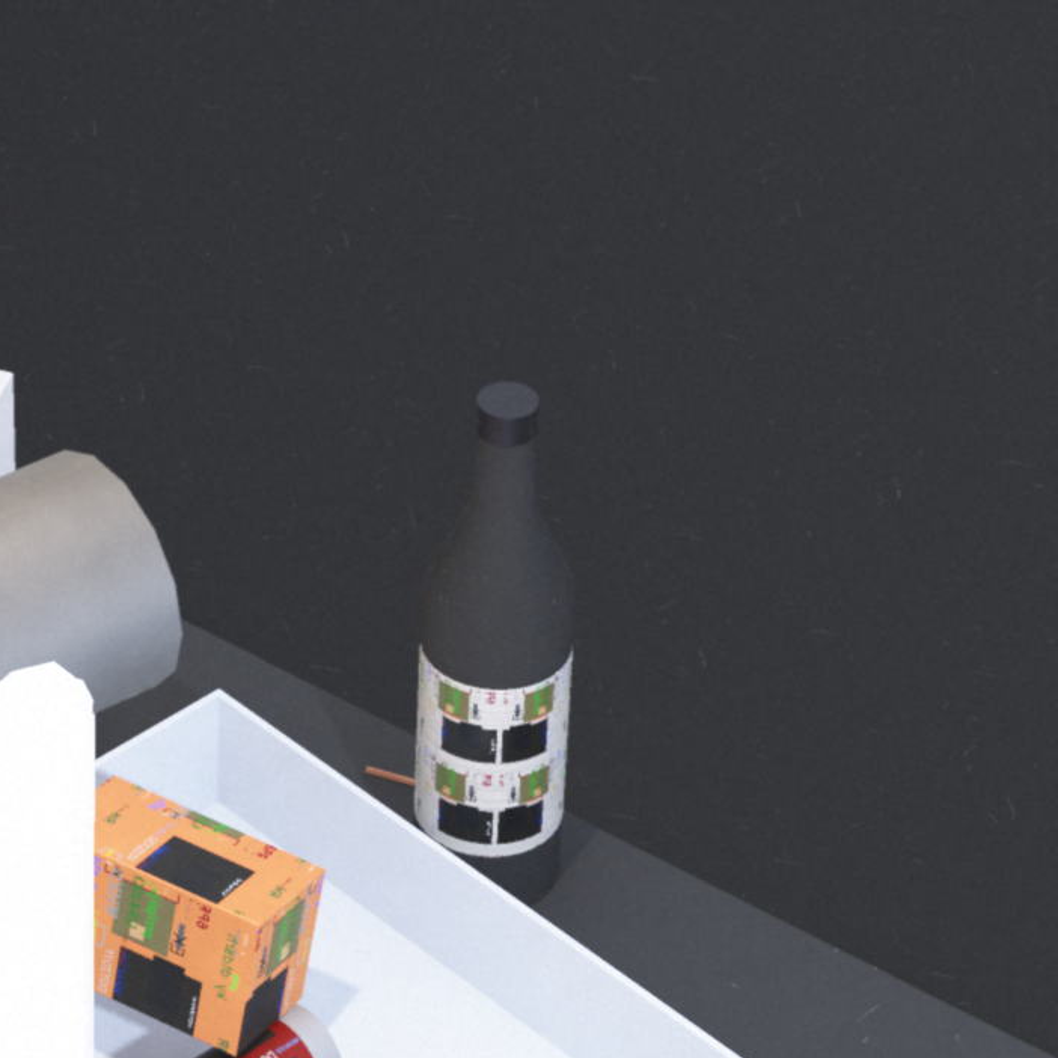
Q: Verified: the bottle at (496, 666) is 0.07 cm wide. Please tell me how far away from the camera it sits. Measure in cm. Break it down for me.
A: 0.07 cm can't be right, so I'll go by the picture.
Physical size ~ 7.5 cm
Edge pixels: (421, 640), (572, 646)
Size in the image = sqrt((572 - 421)**2 + (646 - 640)**2) = 151 px
Focal length ~ 5440 px
Distance from the camera = focal length * physical size / size in the image = 5440 * 7.5 / 151 = 270.2 cm
